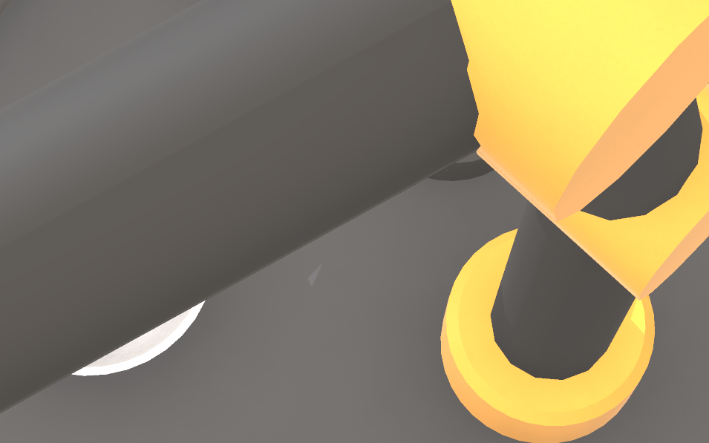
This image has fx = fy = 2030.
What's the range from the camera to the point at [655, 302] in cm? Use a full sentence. The camera is separated from the point at [655, 302] by 74.8 centimetres.
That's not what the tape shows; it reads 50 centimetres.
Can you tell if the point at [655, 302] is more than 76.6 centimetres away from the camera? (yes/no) No
